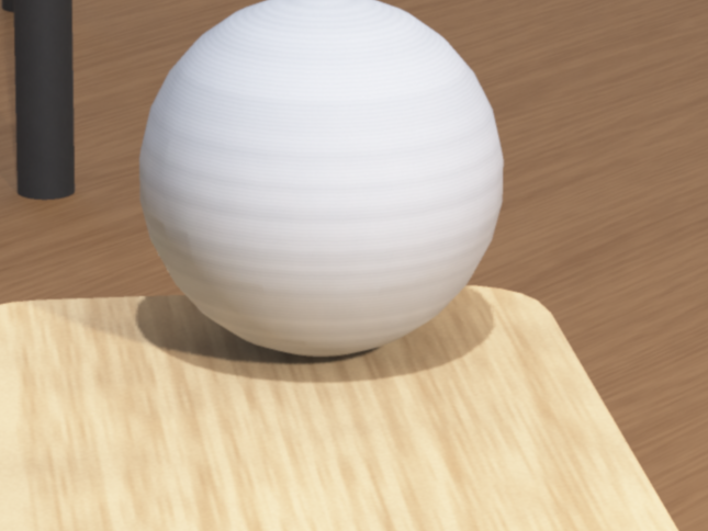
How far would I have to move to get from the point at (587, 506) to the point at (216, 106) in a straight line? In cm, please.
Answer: 10.1 cm
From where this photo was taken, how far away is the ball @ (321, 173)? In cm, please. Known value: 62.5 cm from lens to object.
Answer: 62.5 cm
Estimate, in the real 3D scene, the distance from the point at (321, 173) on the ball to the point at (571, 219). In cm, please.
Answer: 109.3 cm
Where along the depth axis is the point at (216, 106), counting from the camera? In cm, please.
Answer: 63.2 cm
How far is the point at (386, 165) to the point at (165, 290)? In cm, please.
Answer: 98.6 cm
